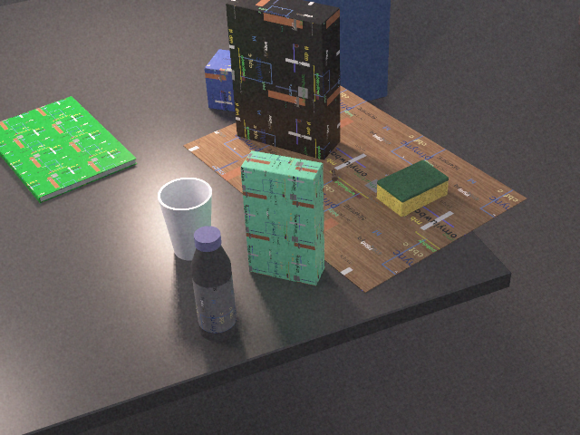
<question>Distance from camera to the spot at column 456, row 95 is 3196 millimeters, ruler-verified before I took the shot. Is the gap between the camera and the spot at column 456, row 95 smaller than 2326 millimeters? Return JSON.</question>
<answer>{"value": false}</answer>
